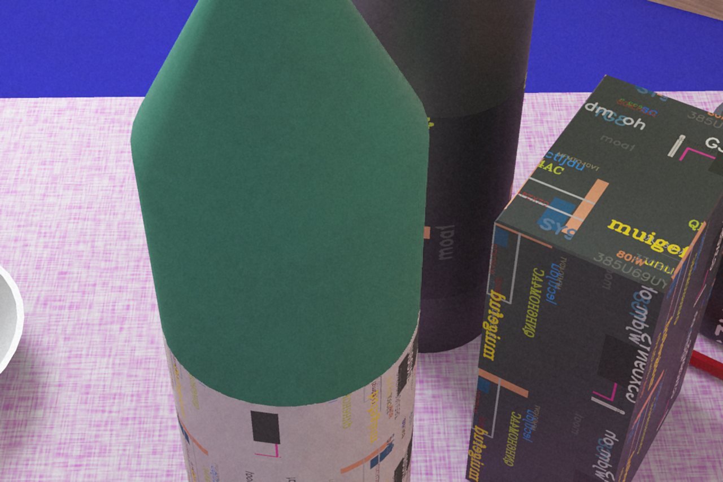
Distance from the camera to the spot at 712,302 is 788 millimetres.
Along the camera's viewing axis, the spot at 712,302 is 788 millimetres out.
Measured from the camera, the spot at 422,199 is 498 millimetres away.
